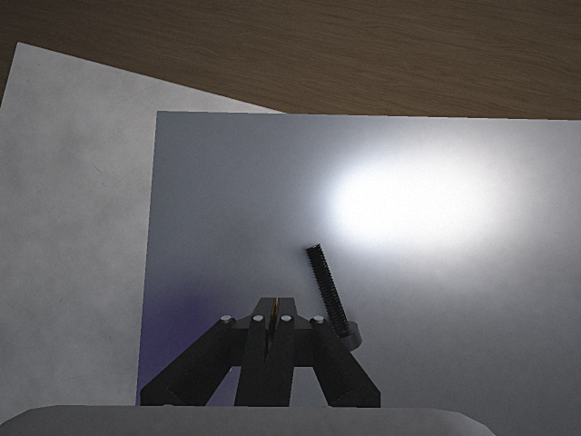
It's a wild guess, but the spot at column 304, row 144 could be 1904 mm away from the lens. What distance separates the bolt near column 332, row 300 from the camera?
214 mm

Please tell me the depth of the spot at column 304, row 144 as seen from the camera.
239 mm

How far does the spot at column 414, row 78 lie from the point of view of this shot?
926 mm

